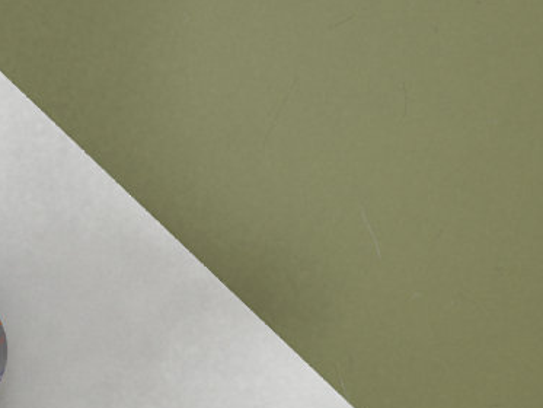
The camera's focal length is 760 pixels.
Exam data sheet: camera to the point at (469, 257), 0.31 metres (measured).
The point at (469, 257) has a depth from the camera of 0.31 metres.
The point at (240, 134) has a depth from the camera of 0.29 metres.
